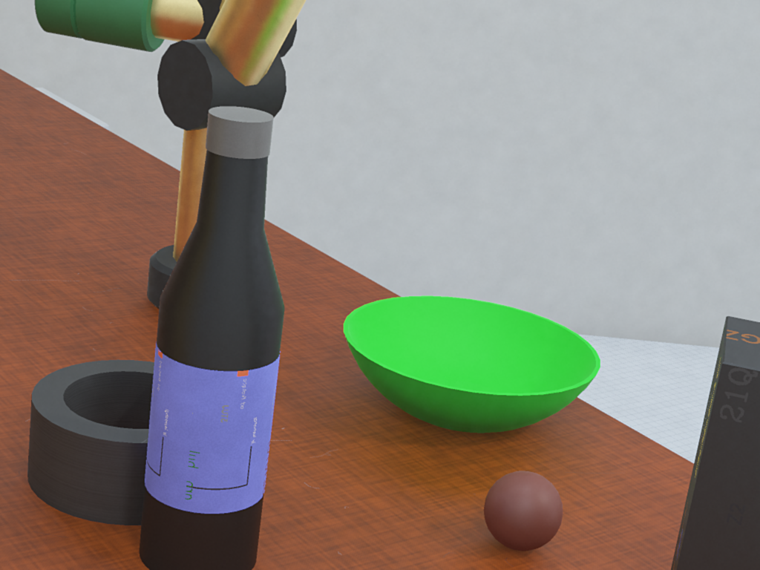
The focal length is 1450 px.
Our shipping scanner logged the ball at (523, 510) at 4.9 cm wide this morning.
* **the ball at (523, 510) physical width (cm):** 4.9
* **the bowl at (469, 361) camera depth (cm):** 119.5
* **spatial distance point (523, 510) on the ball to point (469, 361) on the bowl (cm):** 30.1
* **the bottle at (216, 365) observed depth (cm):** 79.9
